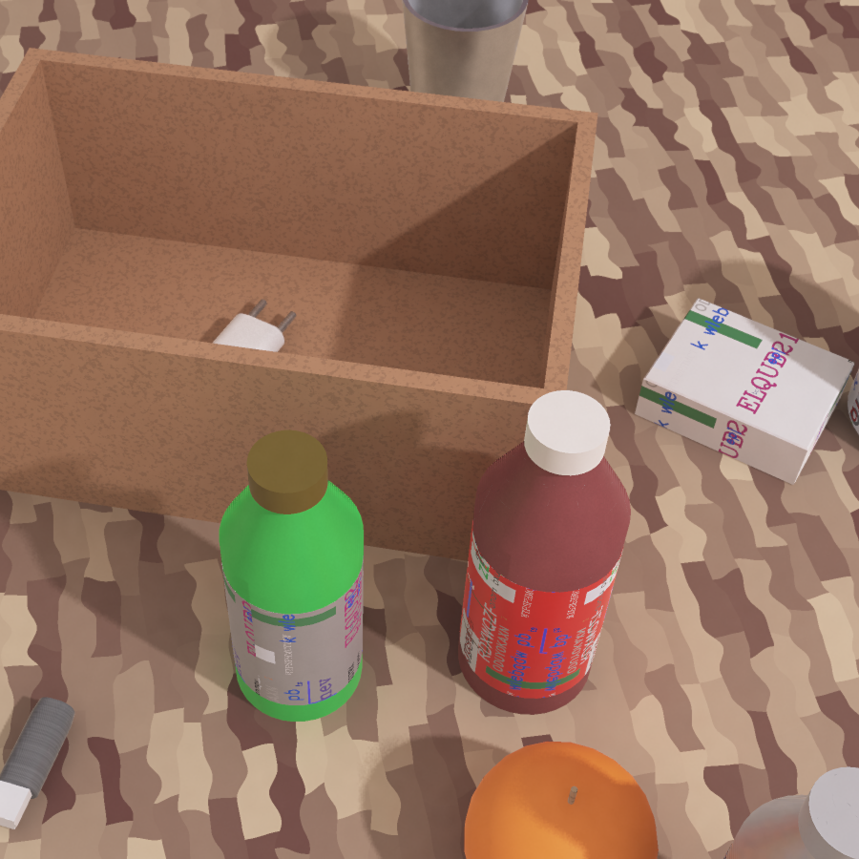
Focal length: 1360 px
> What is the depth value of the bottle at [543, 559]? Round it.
0.52 metres.
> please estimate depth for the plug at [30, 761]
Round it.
0.57 metres.
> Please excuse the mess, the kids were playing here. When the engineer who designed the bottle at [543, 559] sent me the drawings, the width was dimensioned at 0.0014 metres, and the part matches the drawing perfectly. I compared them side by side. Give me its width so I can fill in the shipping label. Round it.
That 0.0014 metres doesn't fit this picture. I'd estimate 0.06 metres.
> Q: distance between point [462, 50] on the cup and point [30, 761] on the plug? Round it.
0.46 metres.
